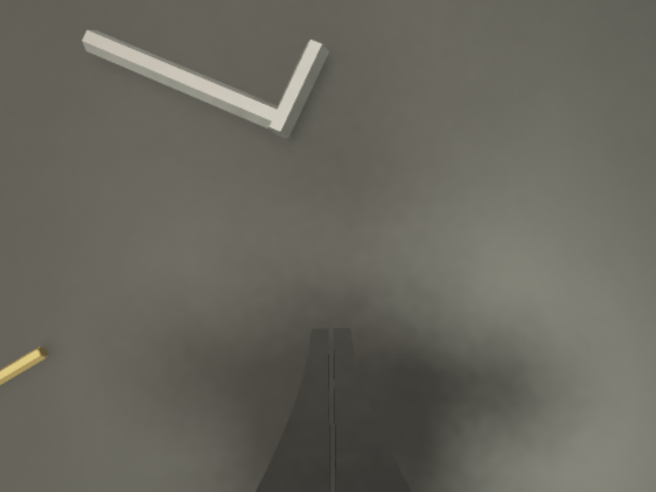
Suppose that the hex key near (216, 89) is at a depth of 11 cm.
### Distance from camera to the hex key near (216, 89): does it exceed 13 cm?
Nope

